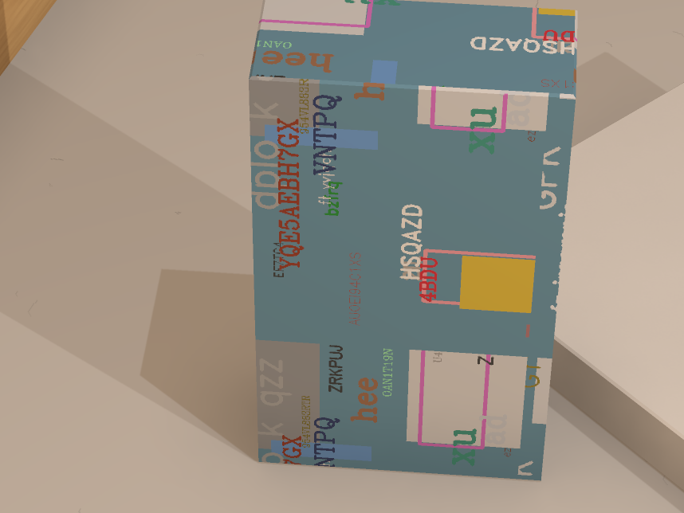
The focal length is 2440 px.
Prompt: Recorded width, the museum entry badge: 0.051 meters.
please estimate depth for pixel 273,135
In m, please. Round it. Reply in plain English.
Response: I'd say 0.7 meters.

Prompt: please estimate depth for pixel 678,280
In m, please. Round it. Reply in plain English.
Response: 0.83 meters.

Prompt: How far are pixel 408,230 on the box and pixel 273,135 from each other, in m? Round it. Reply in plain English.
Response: About 0.05 meters.

